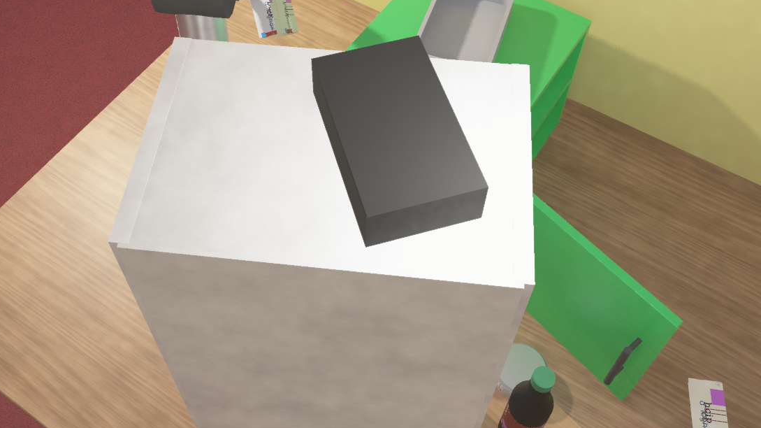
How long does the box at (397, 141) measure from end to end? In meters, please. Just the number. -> 0.161
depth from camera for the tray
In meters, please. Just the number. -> 1.425
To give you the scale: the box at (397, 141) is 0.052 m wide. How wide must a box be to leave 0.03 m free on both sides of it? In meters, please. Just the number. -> 0.112
